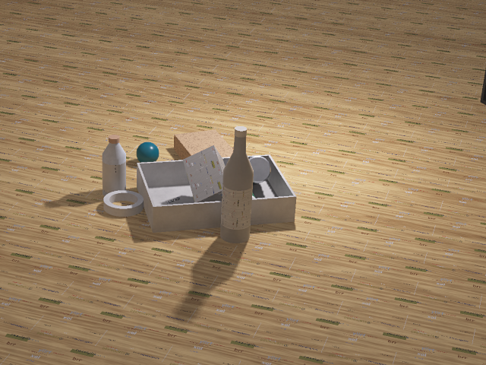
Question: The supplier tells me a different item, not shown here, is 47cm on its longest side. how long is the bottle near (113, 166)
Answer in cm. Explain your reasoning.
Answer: Depth ≈ 280.8 cm
Opposite edges: (113, 134), (113, 191)
Size in pixels = 191 - 134 = 57 px
Focal length ≈ 1050 px
True size = depth · size in pixels / focal length = 280.8 · 57 / 1050 = 15.2 cm
